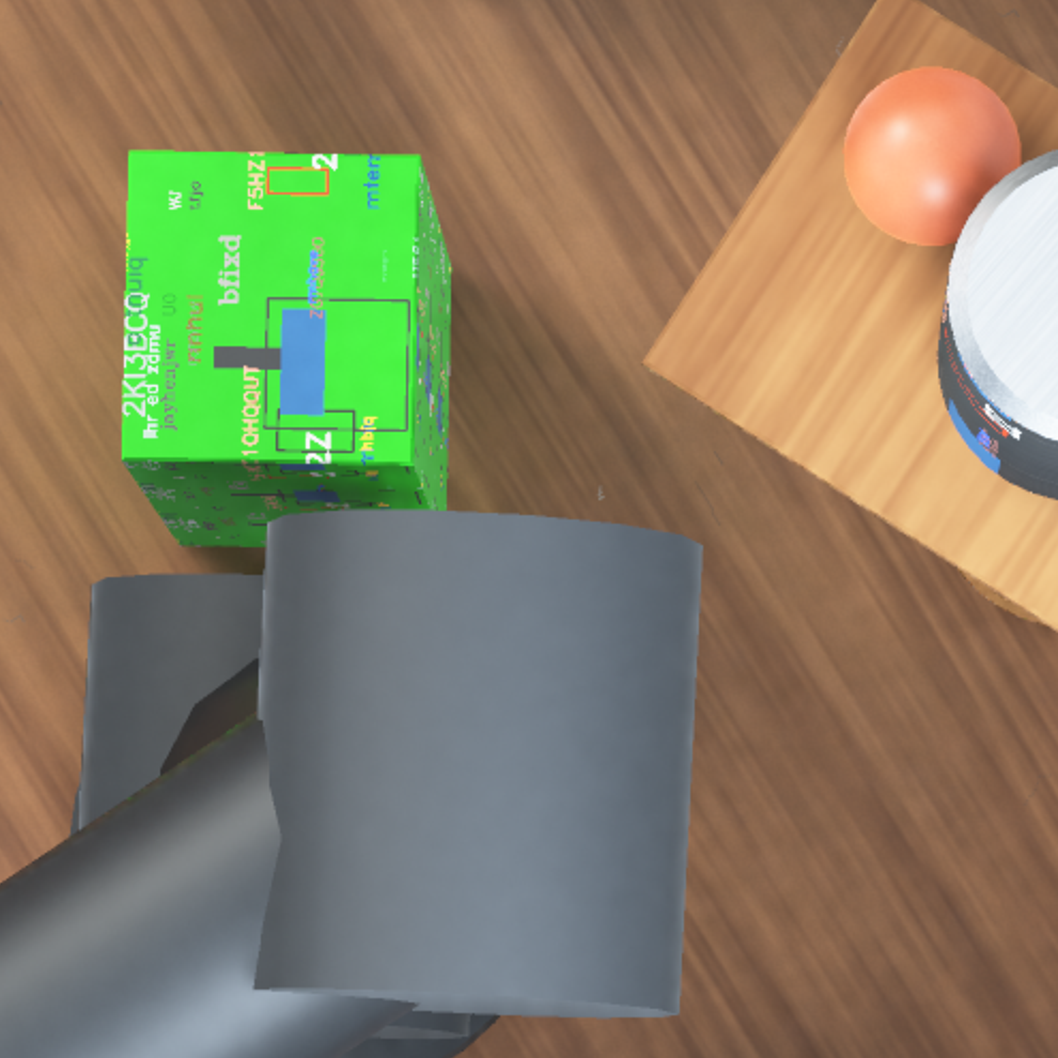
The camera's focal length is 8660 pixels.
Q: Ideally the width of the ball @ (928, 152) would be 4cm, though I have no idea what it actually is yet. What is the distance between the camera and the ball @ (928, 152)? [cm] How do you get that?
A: Physical size ≈ 3.5 cm
Opposite edges: (863, 99), (982, 198)
Size in the image = √((982 − 863)² + (198 − 99)²) = 155 px
Distance = focal length × physical size ÷ size in the image = 8660 × 3.5 ÷ 155 = 195.5 cm
